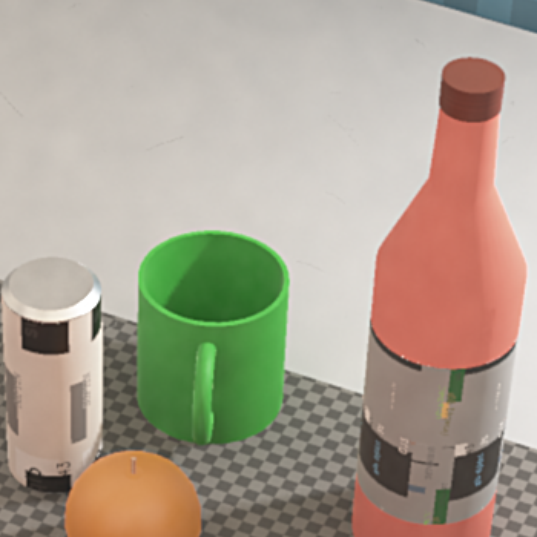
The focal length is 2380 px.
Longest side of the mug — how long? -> Maybe 127 mm.
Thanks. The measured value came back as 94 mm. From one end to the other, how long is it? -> 94 mm.
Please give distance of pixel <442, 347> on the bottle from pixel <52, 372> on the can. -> Straight line: 159 mm.
